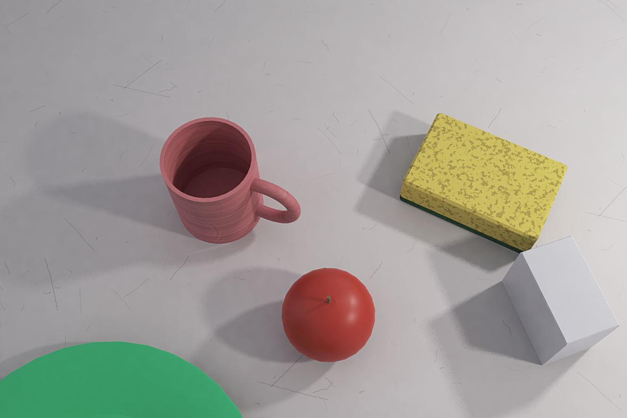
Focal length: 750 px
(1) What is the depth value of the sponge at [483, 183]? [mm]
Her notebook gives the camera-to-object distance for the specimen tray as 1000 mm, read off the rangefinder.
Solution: About 576 mm.
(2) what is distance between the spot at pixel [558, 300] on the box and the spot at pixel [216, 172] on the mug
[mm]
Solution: They're about 284 mm apart.
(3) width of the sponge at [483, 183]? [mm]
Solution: 77 mm or so.
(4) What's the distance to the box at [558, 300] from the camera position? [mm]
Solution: It's 509 mm away.
